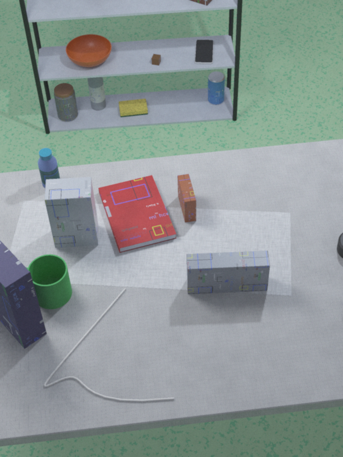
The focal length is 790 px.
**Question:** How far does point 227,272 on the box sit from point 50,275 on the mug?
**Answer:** 0.39 m

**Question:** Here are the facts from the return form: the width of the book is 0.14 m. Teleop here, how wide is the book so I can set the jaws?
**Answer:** 0.14 m

